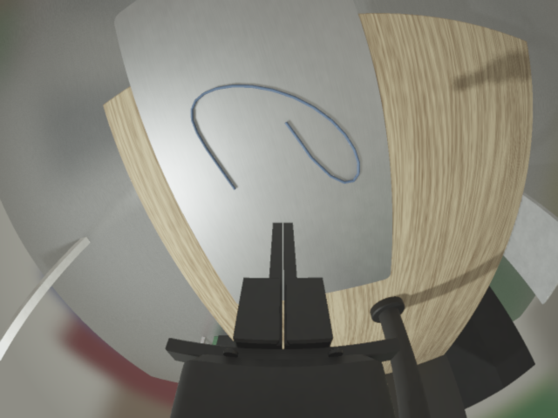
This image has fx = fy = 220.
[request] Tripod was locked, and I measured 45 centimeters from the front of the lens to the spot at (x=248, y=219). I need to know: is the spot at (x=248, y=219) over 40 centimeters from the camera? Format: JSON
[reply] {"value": true}
